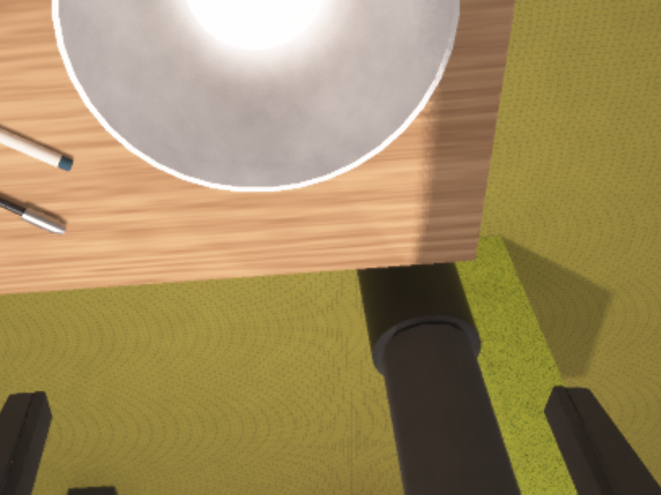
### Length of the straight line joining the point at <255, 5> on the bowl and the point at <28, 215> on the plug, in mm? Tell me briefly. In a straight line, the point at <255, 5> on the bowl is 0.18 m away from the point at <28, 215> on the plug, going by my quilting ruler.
The stated value is 180 millimeters.

